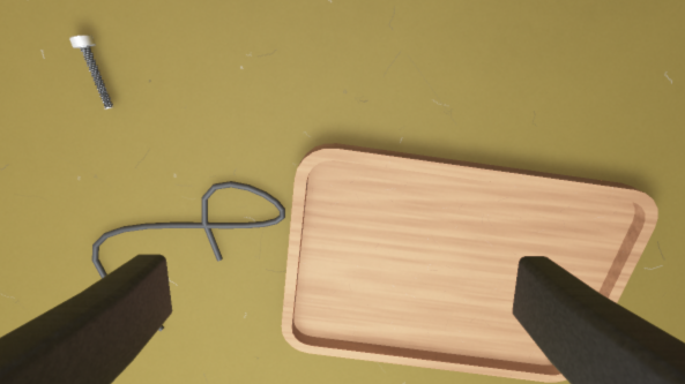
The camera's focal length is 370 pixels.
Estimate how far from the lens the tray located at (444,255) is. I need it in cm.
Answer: About 26.5 centimeters
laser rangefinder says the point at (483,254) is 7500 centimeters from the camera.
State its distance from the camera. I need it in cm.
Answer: Roughly 26.4 centimeters. The 7500 centimeters figure must have the wrong number or unit.
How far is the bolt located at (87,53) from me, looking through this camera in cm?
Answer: About 21.8 centimeters
